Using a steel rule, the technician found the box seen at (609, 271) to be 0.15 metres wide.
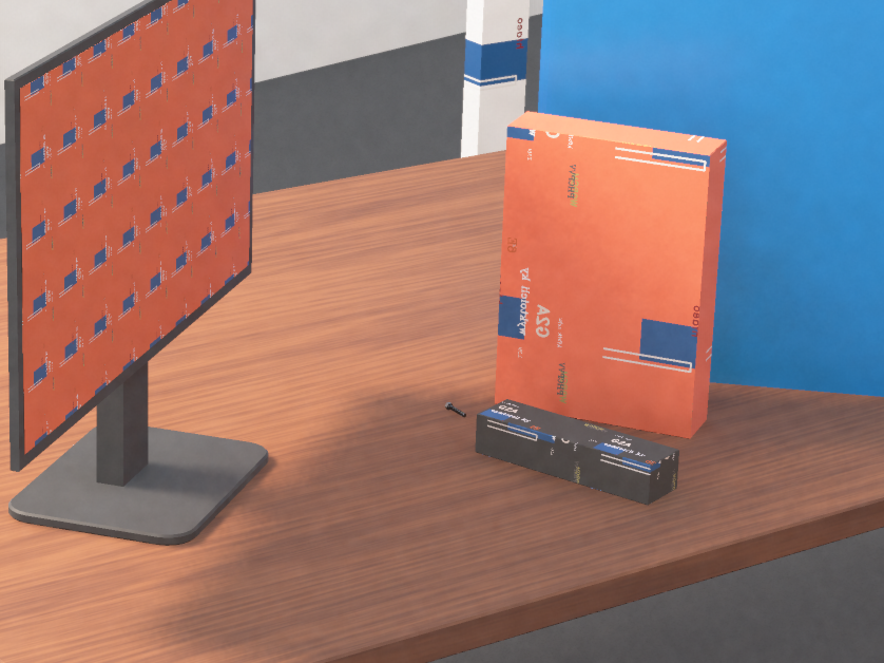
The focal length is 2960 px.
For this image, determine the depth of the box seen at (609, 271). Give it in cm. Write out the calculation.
True span ≈ 15.0 cm (your figure)
Opposite edges: (501, 267), (716, 283)
Span in pixels = sqrt((716 - 501)^2 + (283 - 267)^2) = 216 px
Depth = focal length * true span / span in pixels = 2960 * 15.0 / 216 = 205.6 cm
